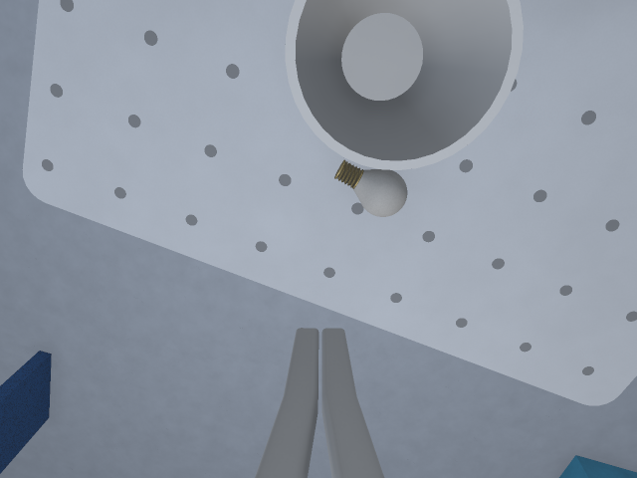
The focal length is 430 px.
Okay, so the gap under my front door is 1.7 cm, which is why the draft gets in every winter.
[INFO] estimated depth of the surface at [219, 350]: 126 cm.
